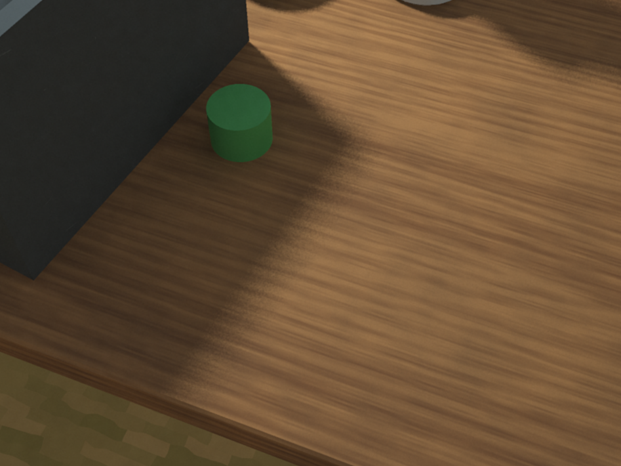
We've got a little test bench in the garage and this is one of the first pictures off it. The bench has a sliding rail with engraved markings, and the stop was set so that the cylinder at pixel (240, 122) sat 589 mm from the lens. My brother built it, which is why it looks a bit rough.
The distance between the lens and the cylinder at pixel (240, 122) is 589 mm.
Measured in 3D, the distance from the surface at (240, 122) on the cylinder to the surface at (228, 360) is 168 mm.
